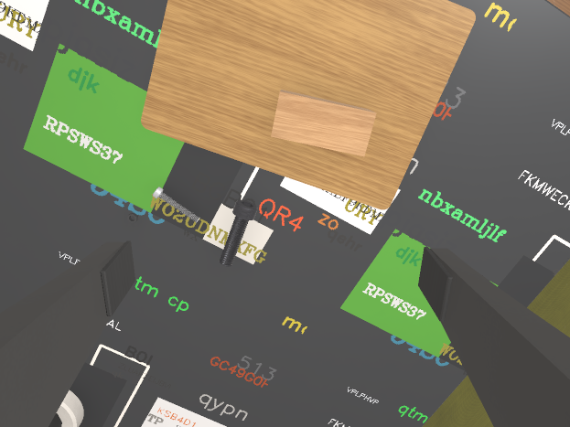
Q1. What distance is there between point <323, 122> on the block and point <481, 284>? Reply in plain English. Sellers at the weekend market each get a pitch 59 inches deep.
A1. 11.4 inches

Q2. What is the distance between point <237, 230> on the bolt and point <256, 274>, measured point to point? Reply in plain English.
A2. Close to 2.7 inches.

